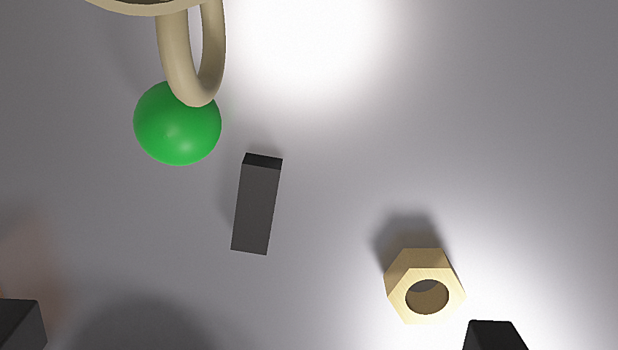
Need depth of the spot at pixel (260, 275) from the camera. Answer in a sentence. Seen from the camera, the spot at pixel (260, 275) lies at a depth of 28.8 centimetres.
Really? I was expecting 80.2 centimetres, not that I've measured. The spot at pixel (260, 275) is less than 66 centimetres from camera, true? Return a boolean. true
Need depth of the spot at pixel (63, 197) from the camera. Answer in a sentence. Seen from the camera, the spot at pixel (63, 197) lies at a depth of 26.9 centimetres.
